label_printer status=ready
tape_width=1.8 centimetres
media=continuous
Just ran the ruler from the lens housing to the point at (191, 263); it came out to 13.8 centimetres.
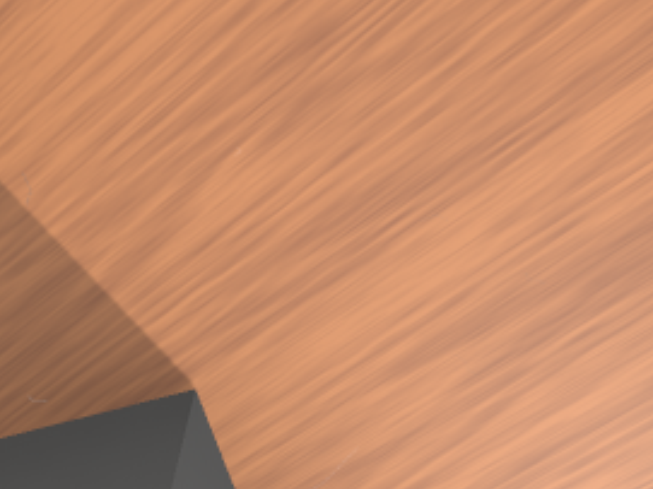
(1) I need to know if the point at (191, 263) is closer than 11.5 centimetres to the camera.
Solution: No.
